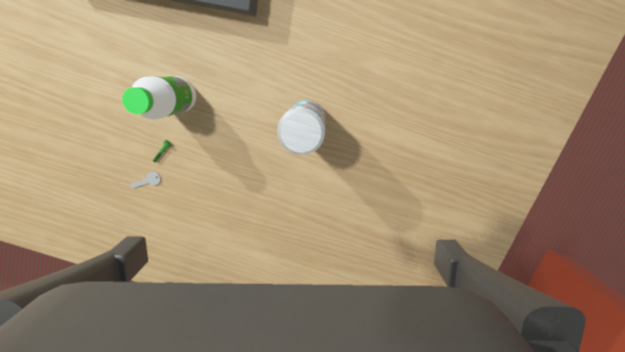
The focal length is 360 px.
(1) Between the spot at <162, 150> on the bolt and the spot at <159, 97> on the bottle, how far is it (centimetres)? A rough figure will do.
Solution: Straight line: 13cm.
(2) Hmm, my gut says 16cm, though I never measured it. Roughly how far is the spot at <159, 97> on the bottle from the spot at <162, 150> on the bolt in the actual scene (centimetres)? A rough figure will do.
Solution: They're about 13cm apart.
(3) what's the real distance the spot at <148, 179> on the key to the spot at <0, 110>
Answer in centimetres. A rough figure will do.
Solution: approx 24cm
